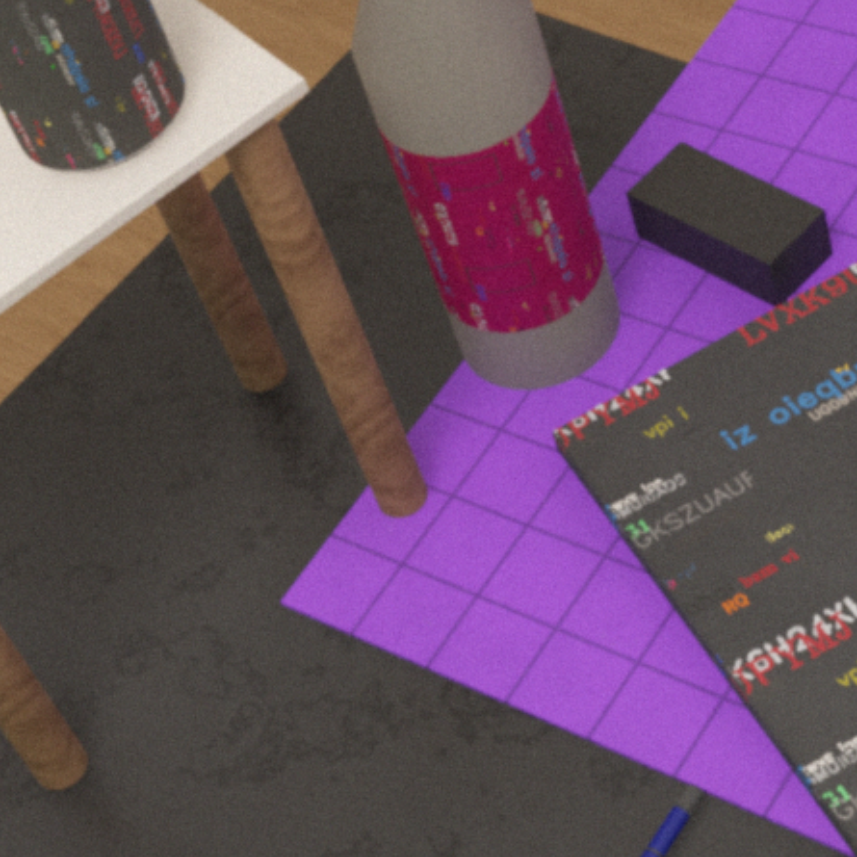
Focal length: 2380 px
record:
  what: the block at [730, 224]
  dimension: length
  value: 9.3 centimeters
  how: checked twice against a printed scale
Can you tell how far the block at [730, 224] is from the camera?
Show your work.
Real size ~ 9.3 cm (given)
Edge pixels: (641, 177), (818, 267)
Size in the image = sqrt((818 - 641)**2 + (267 - 177)**2) = 199 px
Distance from the camera = focal length * real size / size in the image = 2380 * 9.3 / 199 = 111.2 cm
